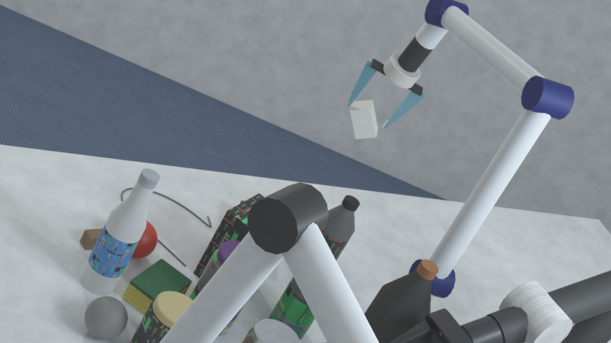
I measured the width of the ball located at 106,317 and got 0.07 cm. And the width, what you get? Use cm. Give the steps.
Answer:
0.07 cm can't be right, so I'll go by the picture.
Distance ≈ 199.8 cm
Opposite edges: (90, 333), (121, 302)
Size in the image = √((121 - 90)² + (333 - 302)²) = 44 px
Focal length ≈ 1310 px
Actual size = distance × size in the image / focal length = 199.8 × 44 / 1310 = 6.7 cm
